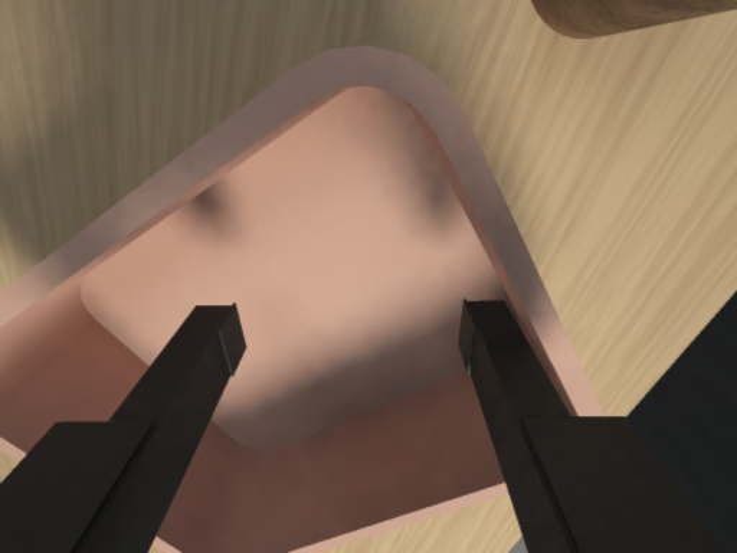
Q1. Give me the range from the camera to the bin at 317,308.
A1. Roughly 177mm

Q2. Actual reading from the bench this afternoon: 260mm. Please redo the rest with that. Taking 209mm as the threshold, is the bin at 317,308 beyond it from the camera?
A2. Yes

